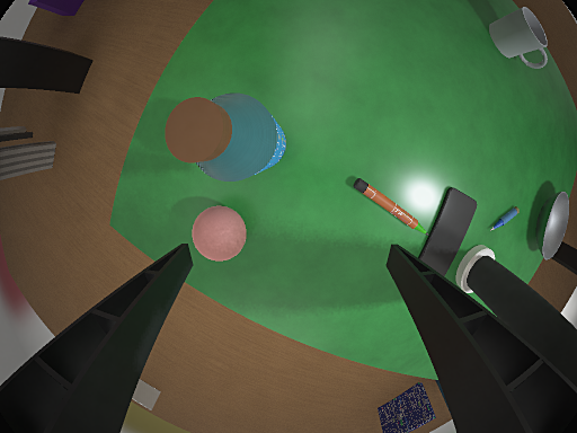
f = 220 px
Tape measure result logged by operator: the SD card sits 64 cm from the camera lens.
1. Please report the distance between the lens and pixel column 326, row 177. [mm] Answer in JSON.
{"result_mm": 261}
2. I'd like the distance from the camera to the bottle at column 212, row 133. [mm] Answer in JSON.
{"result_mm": 84}
